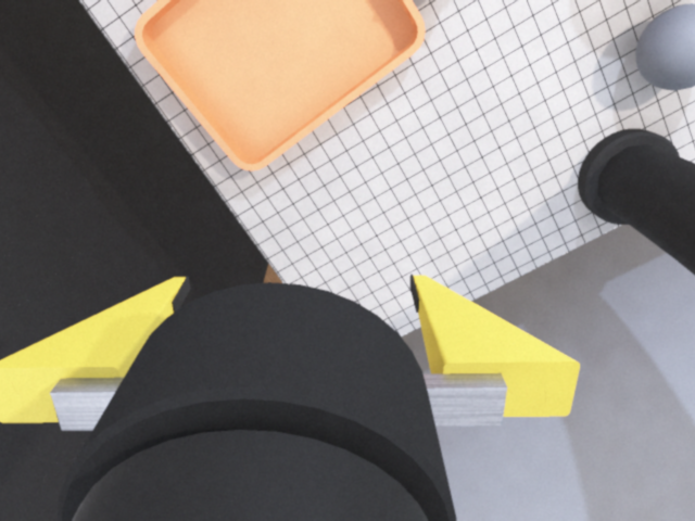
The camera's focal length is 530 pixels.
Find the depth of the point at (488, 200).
52.7 centimeters
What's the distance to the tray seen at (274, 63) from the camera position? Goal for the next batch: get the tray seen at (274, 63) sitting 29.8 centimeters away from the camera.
46.8 centimeters
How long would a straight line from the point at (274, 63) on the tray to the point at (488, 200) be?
23.9 centimeters
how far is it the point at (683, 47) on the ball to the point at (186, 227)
67.4 centimeters
